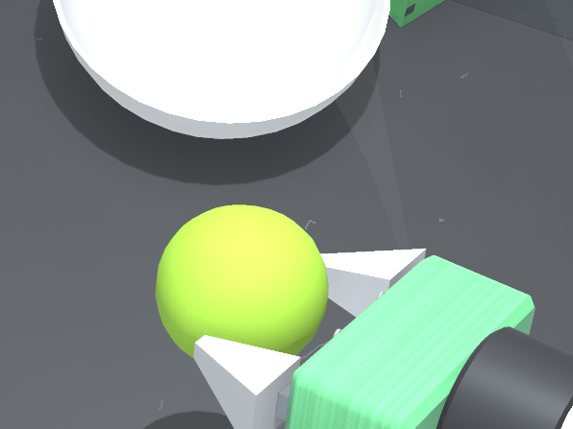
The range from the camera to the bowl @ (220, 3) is 101.1 centimeters.
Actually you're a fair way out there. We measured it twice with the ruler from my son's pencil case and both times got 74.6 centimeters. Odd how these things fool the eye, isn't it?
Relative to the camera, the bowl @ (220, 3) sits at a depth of 74.6 centimeters.
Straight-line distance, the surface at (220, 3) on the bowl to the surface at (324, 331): 15.4 centimeters.
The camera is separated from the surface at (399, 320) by 51.5 centimeters.
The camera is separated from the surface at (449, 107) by 73.6 centimeters.
